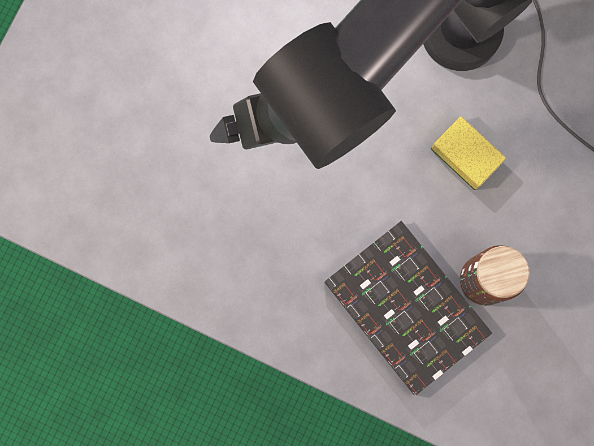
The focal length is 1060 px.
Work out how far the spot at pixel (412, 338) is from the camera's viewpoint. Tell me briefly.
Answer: 1.586 meters or so.
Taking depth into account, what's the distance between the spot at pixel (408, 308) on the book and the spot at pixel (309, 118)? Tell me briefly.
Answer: That's roughly 0.669 meters.
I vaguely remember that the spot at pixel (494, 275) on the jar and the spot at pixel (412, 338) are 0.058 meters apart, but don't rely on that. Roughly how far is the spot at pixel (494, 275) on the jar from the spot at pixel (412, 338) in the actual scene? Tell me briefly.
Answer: Estimated: 0.173 meters.
